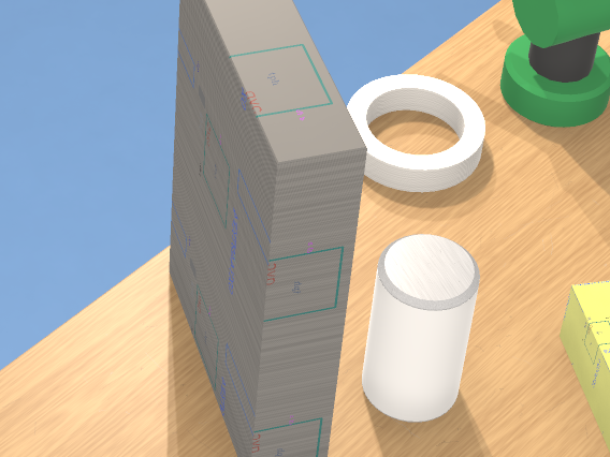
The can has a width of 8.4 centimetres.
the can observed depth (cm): 162.9
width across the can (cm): 8.4
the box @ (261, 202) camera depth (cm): 147
